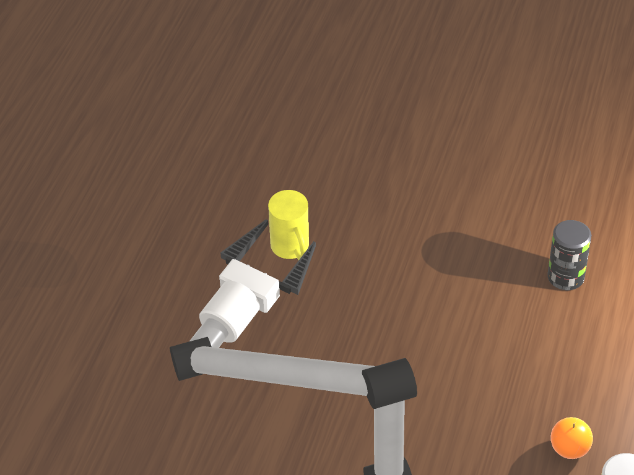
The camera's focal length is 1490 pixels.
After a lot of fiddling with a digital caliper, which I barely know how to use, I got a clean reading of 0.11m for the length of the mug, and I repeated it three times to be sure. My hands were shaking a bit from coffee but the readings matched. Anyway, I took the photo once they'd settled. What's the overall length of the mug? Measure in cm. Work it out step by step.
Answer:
Actual span ≈ 11.0 cm (your figure)
Answer: 11.0 cm
